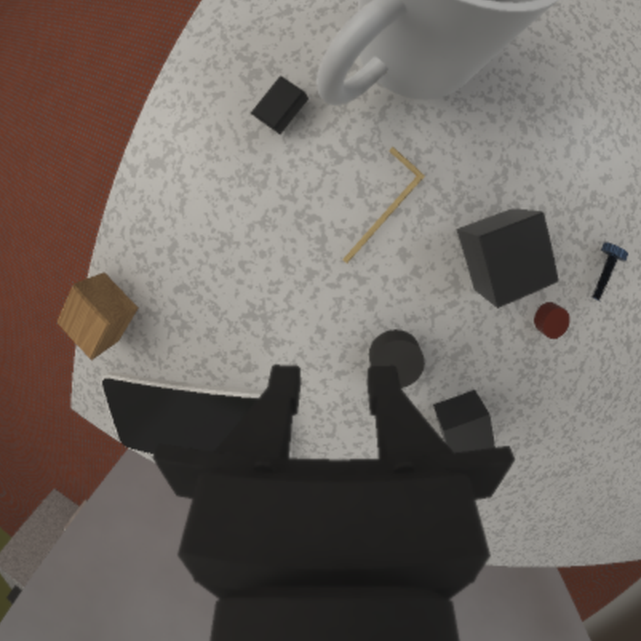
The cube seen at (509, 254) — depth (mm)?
147 mm

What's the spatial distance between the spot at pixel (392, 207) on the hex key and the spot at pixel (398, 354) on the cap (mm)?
80 mm

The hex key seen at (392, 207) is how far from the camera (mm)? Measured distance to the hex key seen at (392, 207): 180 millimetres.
180 mm

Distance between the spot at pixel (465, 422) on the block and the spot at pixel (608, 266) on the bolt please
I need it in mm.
137 mm

